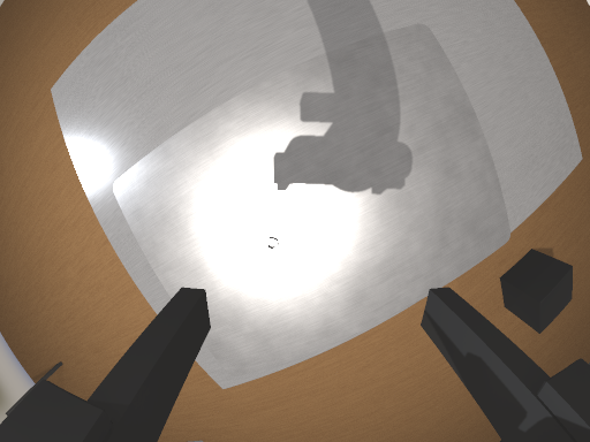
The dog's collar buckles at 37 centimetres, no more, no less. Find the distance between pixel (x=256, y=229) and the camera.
33.3 centimetres
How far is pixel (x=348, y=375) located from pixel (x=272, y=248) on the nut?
148.8 centimetres
